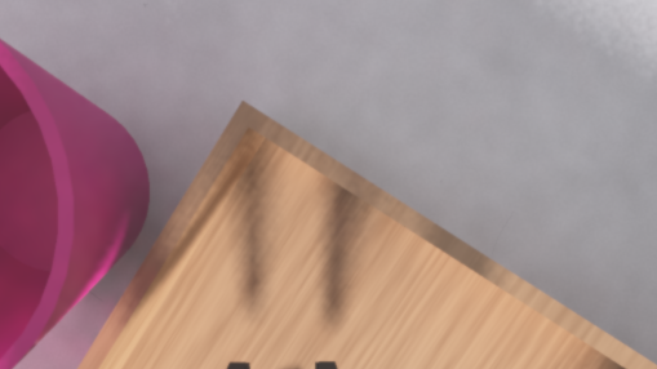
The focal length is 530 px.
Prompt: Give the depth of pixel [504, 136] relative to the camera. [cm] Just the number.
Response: 16.9

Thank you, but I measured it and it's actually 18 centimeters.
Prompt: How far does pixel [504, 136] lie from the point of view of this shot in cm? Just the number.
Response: 18

